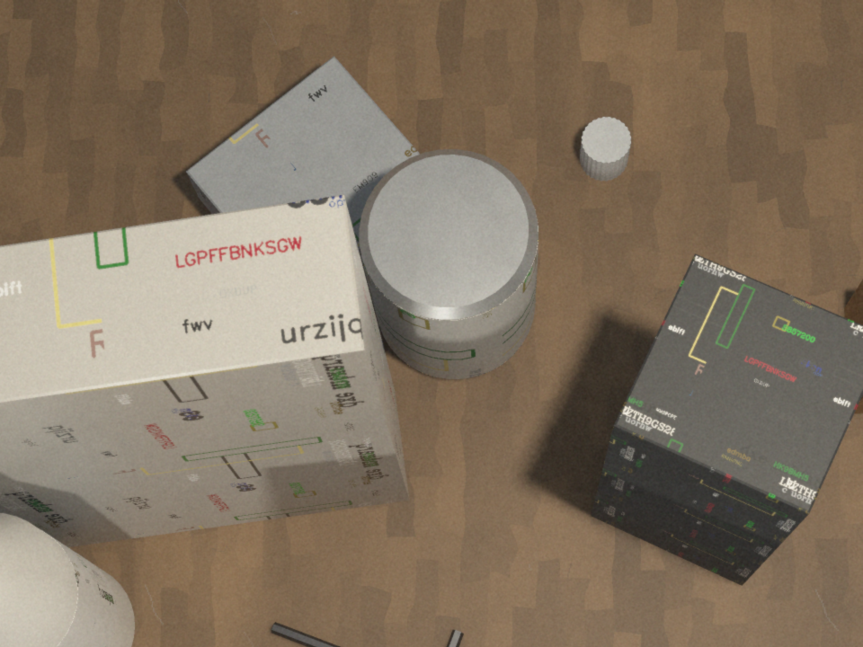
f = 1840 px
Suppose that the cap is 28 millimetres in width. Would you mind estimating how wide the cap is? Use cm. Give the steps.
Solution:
Real span = 2.8 cm (your figure)
There's nothing to calculate: the width is 2.8 cm.
